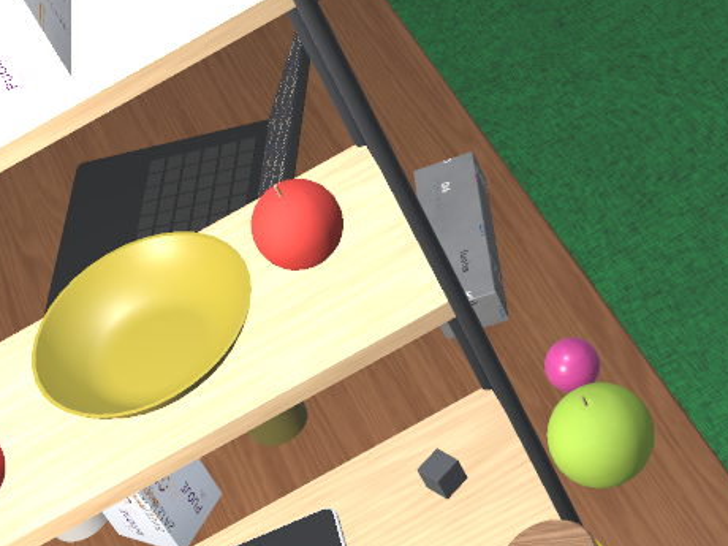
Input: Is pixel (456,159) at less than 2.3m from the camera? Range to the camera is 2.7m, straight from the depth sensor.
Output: no
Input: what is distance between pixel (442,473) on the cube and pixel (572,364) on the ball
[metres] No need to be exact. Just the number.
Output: 0.2
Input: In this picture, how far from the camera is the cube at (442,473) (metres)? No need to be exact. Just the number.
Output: 2.4
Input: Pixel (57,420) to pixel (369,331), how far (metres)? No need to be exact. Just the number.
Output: 0.3
